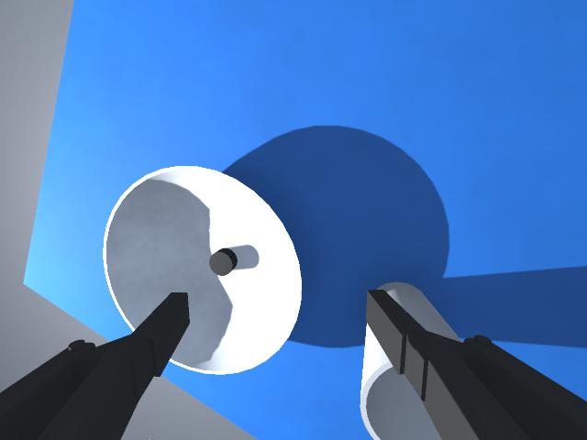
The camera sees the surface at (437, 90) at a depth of 211 mm.
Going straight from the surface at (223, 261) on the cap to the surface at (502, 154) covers 233 mm.
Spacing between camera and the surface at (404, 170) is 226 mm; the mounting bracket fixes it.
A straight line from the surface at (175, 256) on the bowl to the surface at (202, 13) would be 219 mm long.
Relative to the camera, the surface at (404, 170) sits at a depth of 226 mm.
